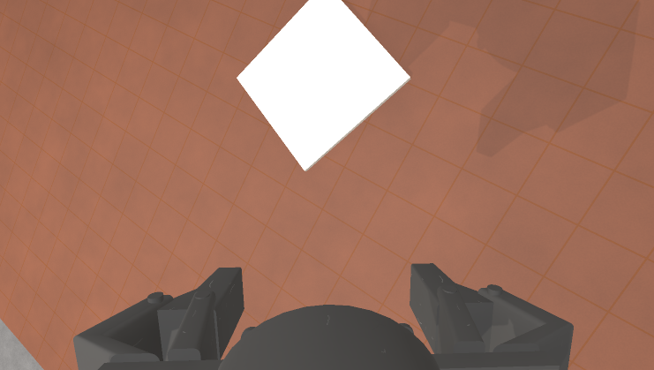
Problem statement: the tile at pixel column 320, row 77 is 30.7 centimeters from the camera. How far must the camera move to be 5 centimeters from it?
It works out to 25.7 centimeters.
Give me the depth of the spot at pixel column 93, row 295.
Along the camera's viewing axis, the spot at pixel column 93, row 295 is 41.7 centimeters out.
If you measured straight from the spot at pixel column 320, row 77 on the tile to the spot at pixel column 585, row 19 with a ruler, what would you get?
The vector from the spot at pixel column 320, row 77 on the tile to the spot at pixel column 585, row 19 has a length of 21.3 centimeters.
